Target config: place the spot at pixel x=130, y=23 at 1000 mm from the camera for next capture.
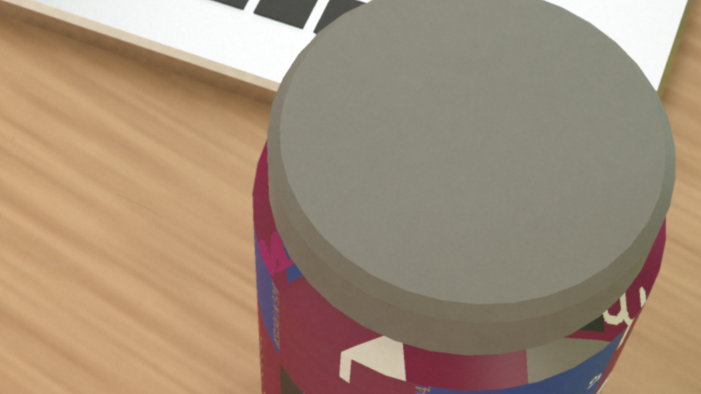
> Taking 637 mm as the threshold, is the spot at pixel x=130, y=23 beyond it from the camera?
nope
